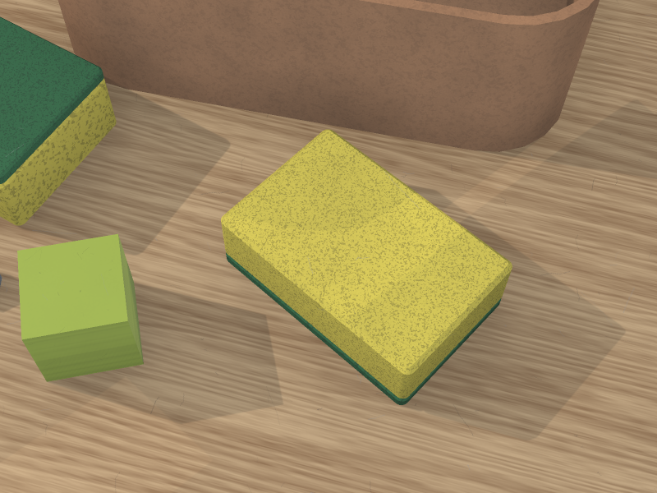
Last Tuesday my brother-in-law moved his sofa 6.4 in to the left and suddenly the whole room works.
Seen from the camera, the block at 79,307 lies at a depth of 15 in.
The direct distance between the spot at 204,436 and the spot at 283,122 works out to 6 in.
